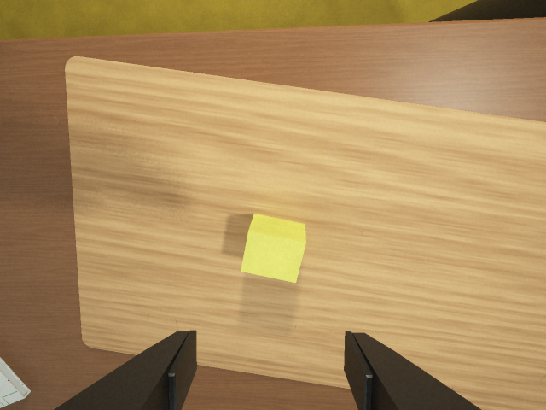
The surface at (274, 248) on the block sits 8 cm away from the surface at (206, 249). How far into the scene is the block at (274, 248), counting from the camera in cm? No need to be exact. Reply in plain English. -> The block at (274, 248) has a depth from the camera of 29 cm.
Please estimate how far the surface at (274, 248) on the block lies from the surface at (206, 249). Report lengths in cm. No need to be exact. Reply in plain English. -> The straight-line distance between the surface at (274, 248) on the block and the surface at (206, 249) is 8 cm.
